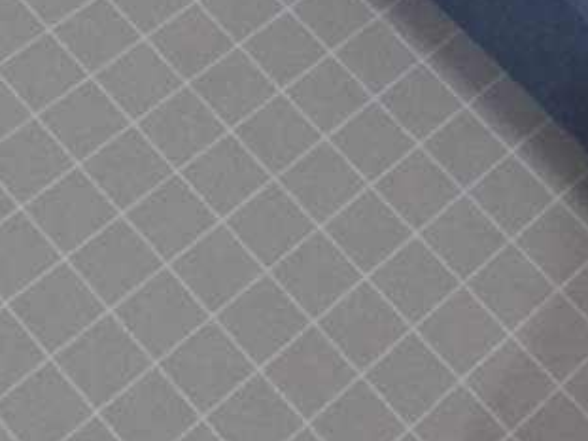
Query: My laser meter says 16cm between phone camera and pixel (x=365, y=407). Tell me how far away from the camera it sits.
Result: 16cm.
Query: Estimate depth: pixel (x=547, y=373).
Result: 16.2cm.
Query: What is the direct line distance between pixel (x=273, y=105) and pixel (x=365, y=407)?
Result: 5.5cm.
